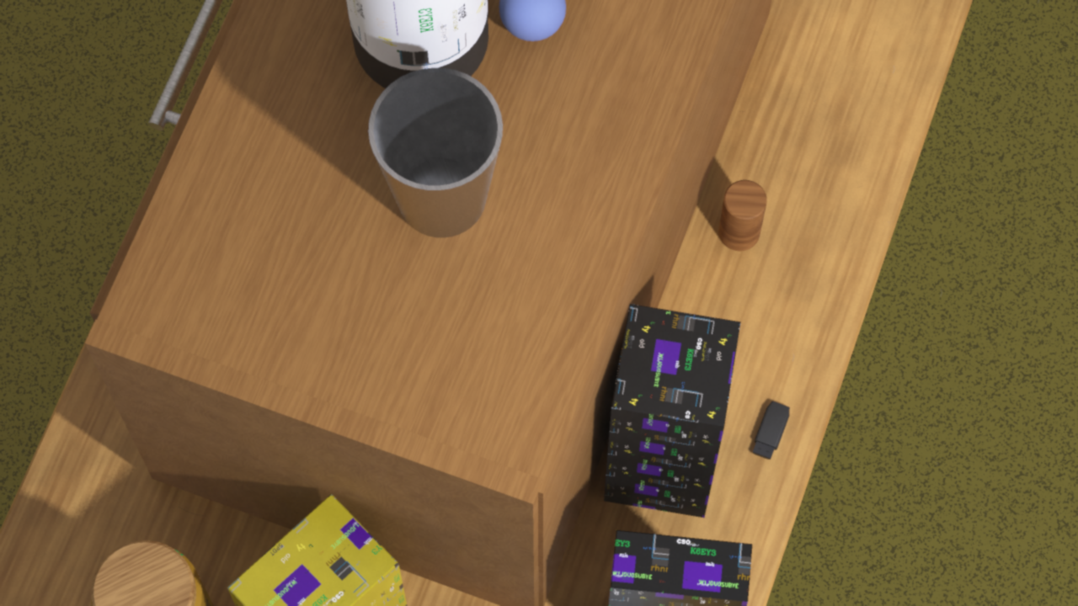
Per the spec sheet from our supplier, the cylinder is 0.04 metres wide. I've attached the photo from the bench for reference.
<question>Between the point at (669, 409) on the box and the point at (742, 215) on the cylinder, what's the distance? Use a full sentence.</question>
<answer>The Euclidean distance from the point at (669, 409) on the box to the point at (742, 215) on the cylinder measures 0.35 metres.</answer>
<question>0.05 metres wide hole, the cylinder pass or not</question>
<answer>Yes</answer>
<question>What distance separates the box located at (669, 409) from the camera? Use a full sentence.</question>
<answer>Measured from the camera, the box located at (669, 409) is 2.23 metres away.</answer>
